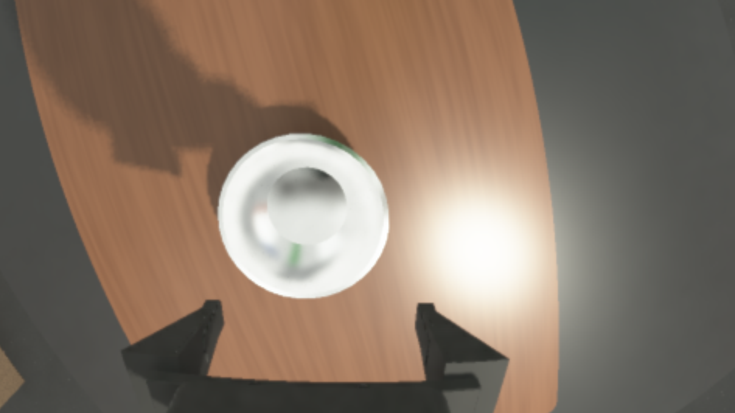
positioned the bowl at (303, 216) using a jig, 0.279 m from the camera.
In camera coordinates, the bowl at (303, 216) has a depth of 0.279 m.
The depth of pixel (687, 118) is 0.278 m.
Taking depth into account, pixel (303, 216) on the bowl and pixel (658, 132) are 0.291 m apart.
